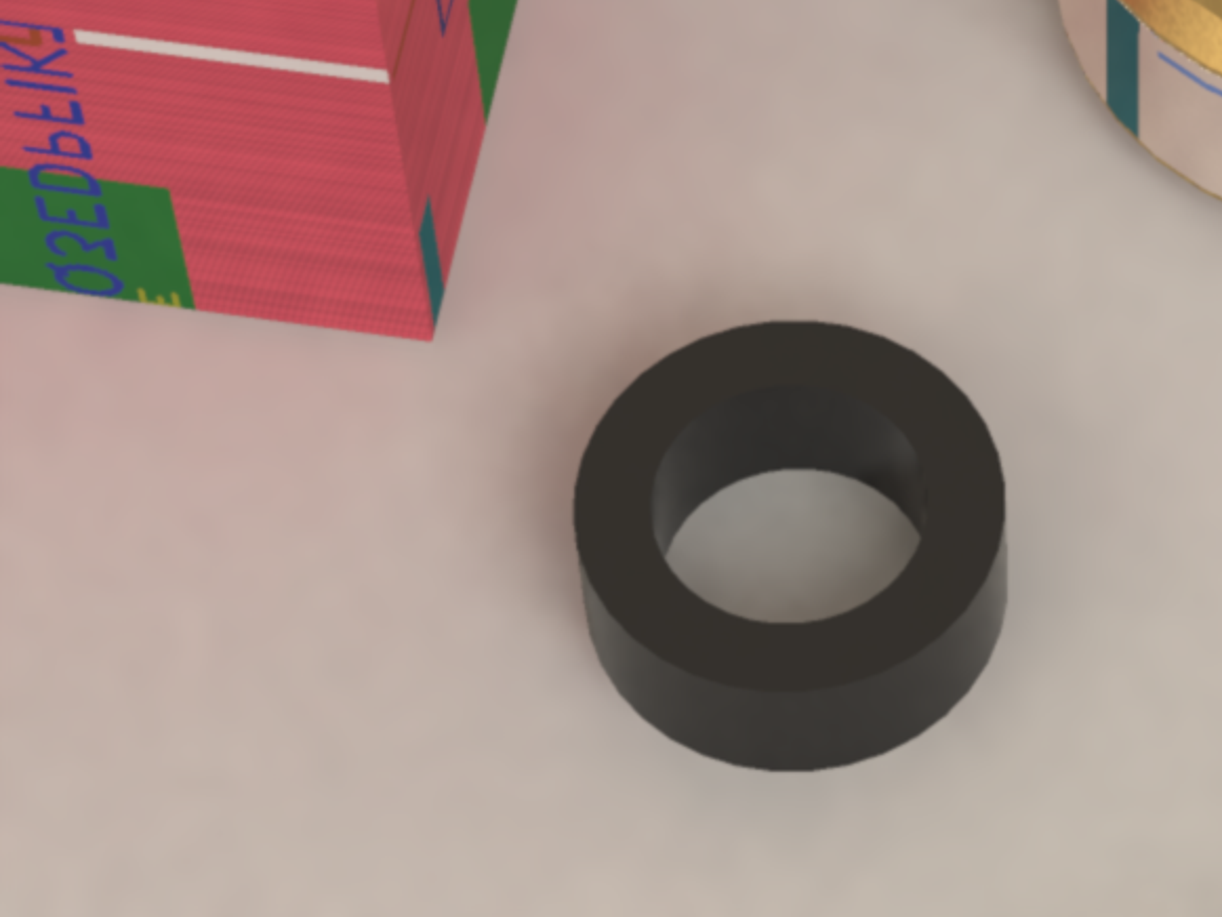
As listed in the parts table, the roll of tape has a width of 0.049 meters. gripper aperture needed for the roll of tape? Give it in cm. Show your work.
Real size ≈ 4.9 cm (your figure)
Answer: 4.9 cm
